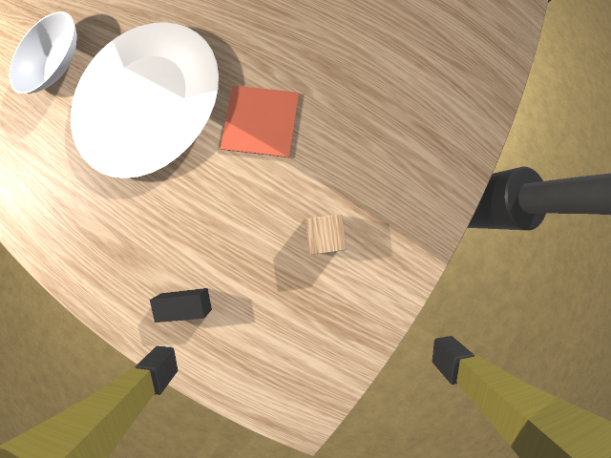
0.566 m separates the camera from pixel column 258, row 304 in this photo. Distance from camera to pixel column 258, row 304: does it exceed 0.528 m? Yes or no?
yes
